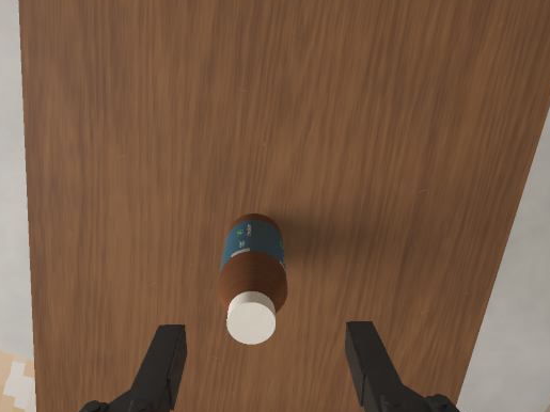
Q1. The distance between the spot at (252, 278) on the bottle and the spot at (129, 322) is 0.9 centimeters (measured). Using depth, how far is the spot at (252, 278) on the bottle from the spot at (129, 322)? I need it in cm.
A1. About 18.9 centimeters, going by the photo. Is 0.9 centimeters a typo?

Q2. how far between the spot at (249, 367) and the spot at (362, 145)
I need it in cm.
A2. 24.2 centimeters

